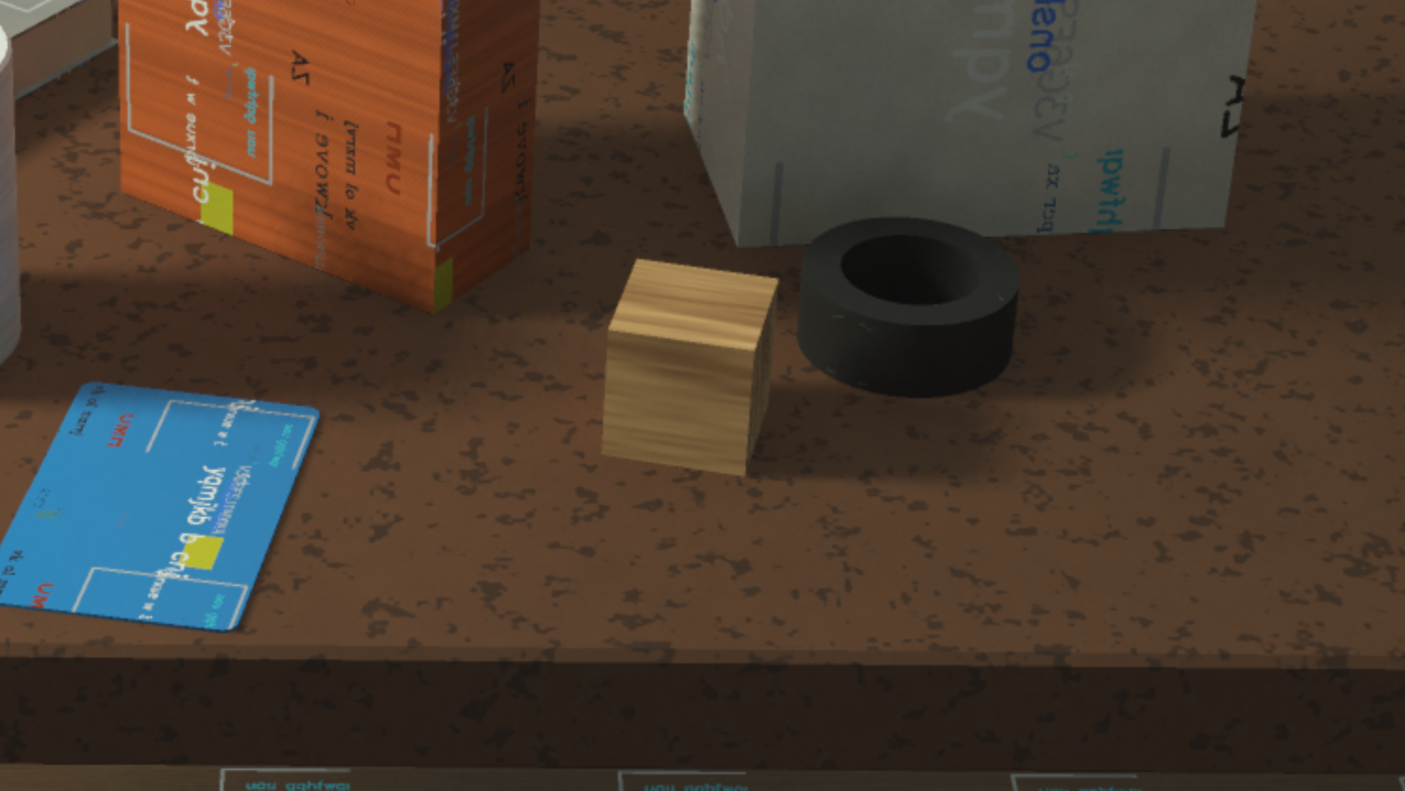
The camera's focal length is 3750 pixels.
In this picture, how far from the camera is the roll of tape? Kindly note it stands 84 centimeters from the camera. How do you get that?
Depth = 84.0 cm (from the question)
There's nothing to calculate: the depth is 84.0 cm.
